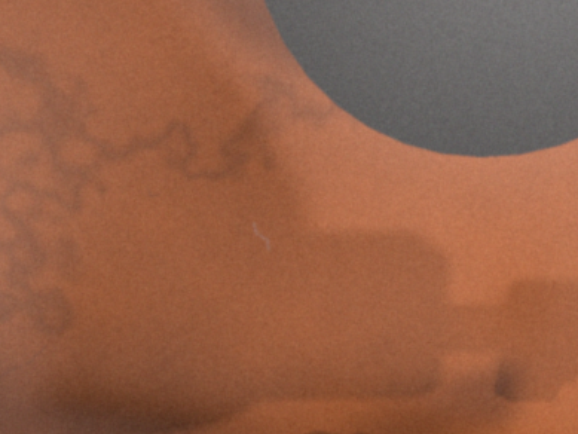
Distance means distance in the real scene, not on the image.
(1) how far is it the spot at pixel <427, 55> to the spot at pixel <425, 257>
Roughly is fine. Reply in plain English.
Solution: As the crow flies, the spot at pixel <427, 55> to the spot at pixel <425, 257> is 5 cm.
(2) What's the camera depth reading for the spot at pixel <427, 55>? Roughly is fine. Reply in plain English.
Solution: The camera is separated from the spot at pixel <427, 55> by 8 cm.
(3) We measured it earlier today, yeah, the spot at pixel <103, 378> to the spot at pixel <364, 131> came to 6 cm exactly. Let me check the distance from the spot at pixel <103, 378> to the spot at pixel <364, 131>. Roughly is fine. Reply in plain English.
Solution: Measured in 3D, the distance from the spot at pixel <103, 378> to the spot at pixel <364, 131> is 6 cm.
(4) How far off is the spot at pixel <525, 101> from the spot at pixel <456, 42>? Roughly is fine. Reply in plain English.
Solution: Measured in 3D, the distance from the spot at pixel <456, 42> to the spot at pixel <525, 101> is 1 cm.
